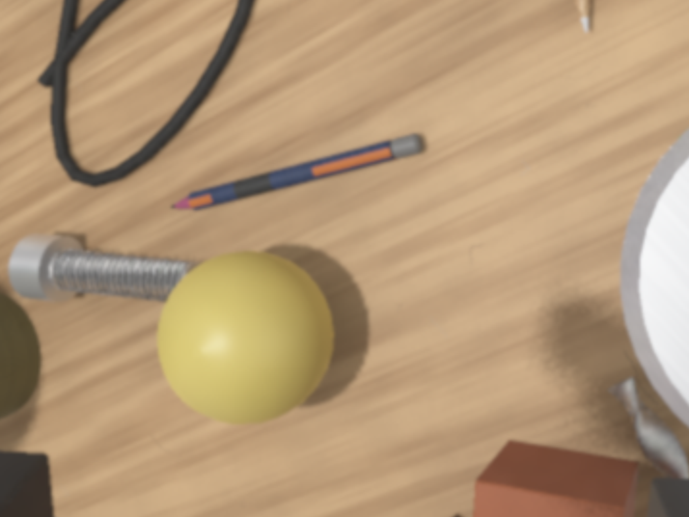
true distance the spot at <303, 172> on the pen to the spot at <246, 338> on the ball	67 millimetres
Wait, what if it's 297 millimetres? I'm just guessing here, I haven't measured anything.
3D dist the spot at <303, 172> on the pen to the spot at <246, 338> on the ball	67 millimetres
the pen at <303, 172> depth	295 millimetres
